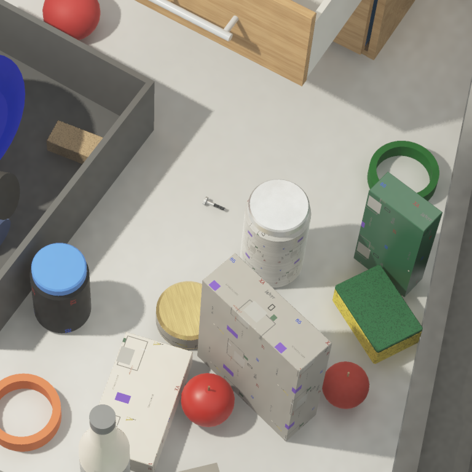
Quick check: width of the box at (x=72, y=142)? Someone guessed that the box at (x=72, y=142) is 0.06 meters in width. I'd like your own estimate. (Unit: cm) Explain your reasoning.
Depth ≈ 234.8 cm
Endpoints: (67, 157), (78, 128)
Span in pixels = √((78 - 67)² + (157 - 128)²) = 31 px
Focal length ≈ 1720 px
Actual span = depth × span in pixels / focal length = 234.8 × 31 / 1720 = 4.2 cm
